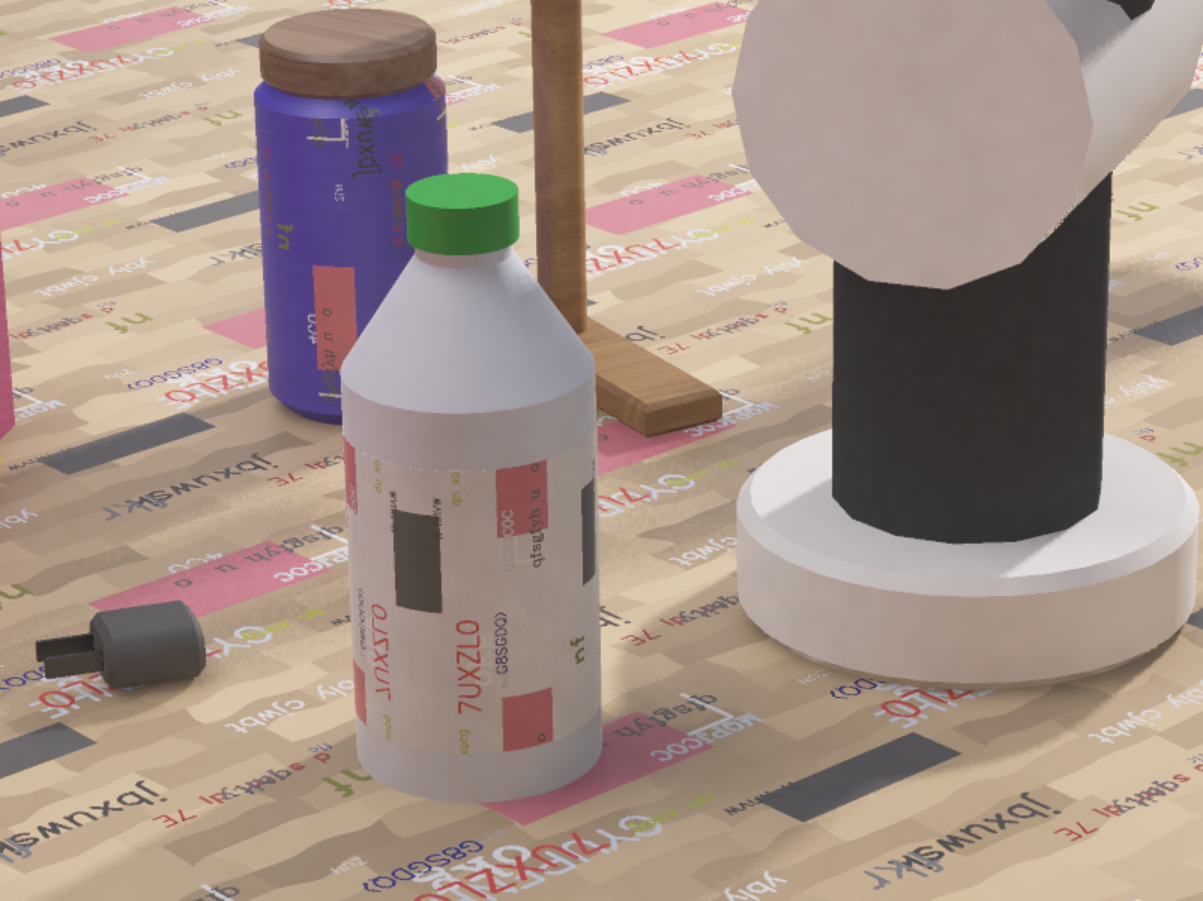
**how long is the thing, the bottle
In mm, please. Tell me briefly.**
Around 172 millimeters long.

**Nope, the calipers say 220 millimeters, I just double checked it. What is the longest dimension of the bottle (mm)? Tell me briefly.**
Using the given value, 220 millimeters.

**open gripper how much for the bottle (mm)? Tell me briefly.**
87 millimeters

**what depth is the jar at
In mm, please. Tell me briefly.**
The camera is 1755 millimeters from the jar.

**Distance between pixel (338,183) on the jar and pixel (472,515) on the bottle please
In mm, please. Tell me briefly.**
Straight line: 360 millimeters.

